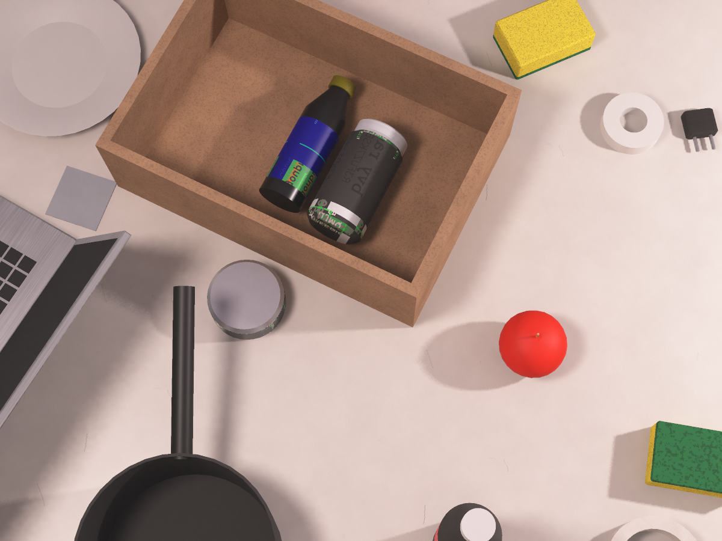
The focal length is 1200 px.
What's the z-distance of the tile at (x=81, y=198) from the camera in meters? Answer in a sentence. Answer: The distance between the lens and the tile at (x=81, y=198) is 1.39 metres.
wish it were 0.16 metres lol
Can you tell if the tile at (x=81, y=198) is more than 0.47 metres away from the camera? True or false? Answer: True
